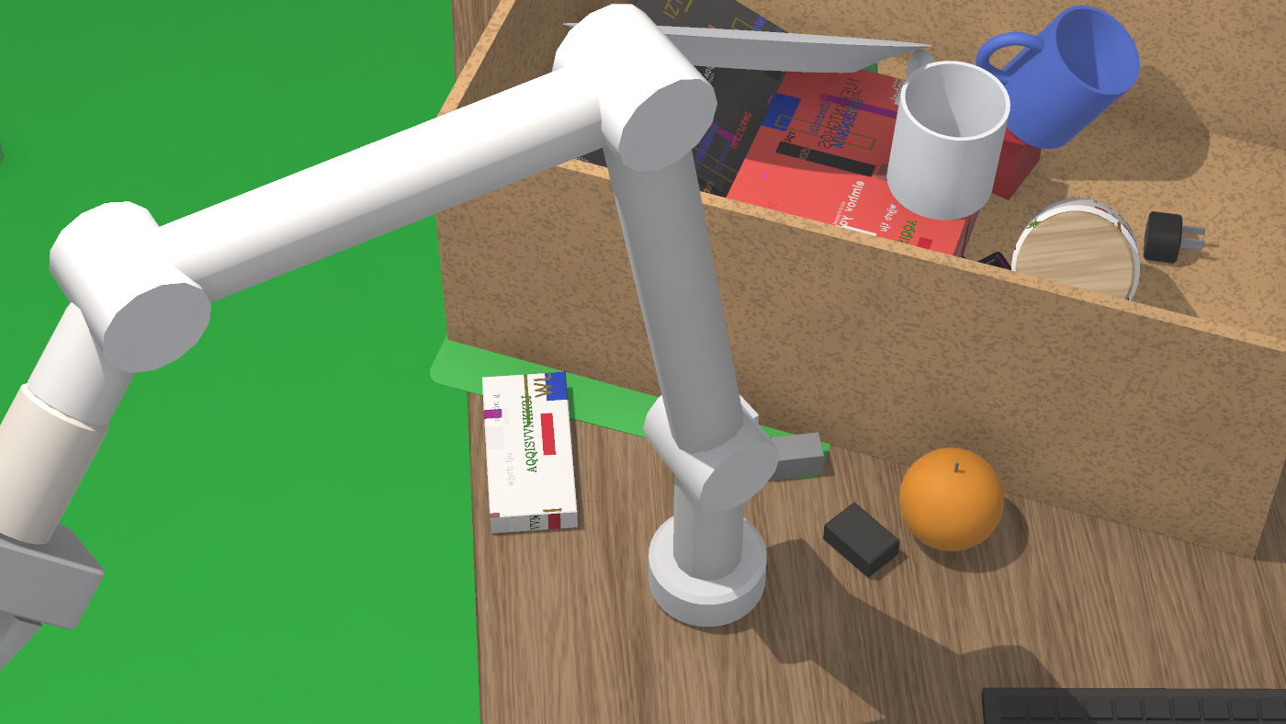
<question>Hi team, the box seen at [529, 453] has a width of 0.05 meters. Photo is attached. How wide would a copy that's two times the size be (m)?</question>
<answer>0.1 meters.</answer>
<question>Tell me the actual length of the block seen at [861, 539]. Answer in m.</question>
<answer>0.04 meters.</answer>
